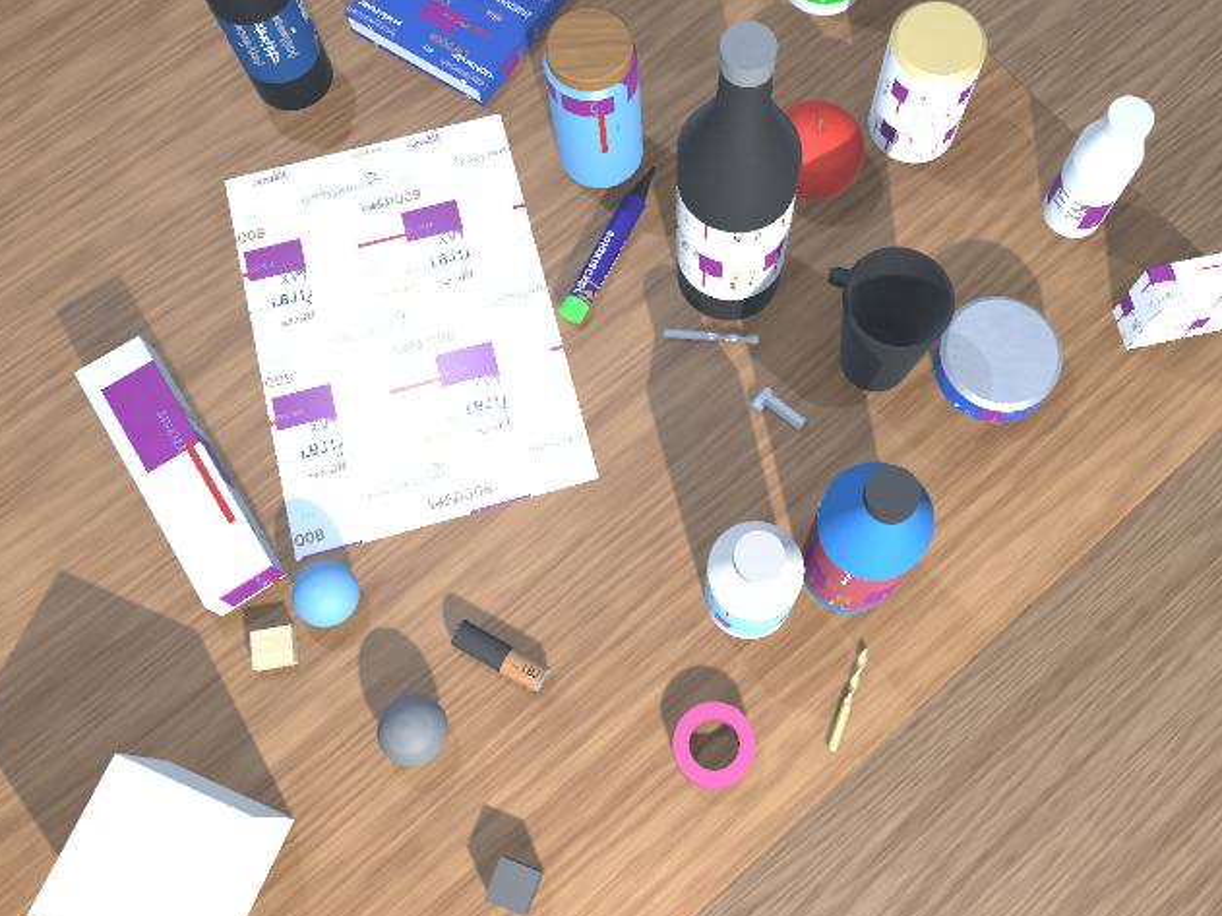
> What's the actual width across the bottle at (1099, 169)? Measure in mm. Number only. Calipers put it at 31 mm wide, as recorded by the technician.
31
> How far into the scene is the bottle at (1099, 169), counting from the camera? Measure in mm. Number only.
656
